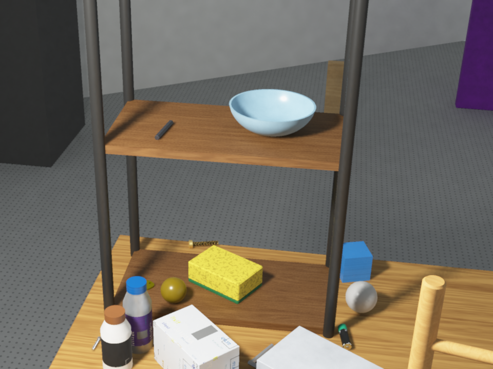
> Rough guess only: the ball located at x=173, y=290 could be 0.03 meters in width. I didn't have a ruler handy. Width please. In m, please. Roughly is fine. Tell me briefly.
Somewhere near 0.04 meters.
